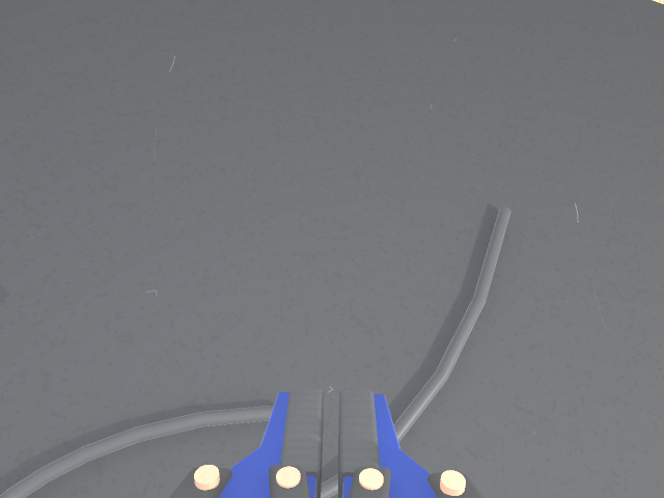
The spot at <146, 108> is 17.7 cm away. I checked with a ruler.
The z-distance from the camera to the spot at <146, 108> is 17.7 cm.
